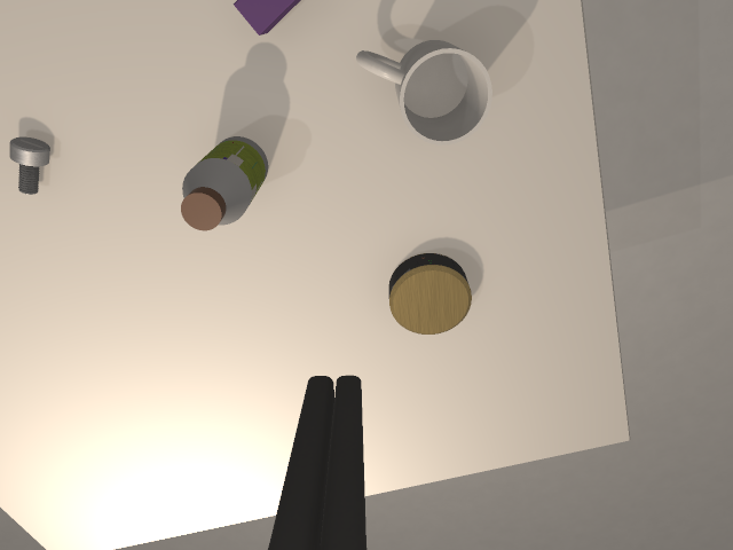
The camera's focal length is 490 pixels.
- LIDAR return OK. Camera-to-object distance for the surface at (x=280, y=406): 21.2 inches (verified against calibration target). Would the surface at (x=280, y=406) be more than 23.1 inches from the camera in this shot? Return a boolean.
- false
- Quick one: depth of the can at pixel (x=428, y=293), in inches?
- about 16.9 inches
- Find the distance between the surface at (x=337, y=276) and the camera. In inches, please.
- about 18 inches
